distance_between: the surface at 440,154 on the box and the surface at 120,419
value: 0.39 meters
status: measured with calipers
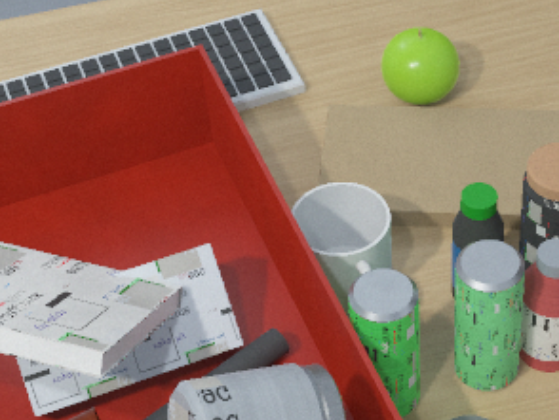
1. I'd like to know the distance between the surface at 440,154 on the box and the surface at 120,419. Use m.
That's given as 0.39 meters.
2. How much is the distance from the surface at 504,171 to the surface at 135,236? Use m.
I get 0.344 meters.
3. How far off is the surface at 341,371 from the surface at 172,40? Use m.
Straight line: 0.484 meters.
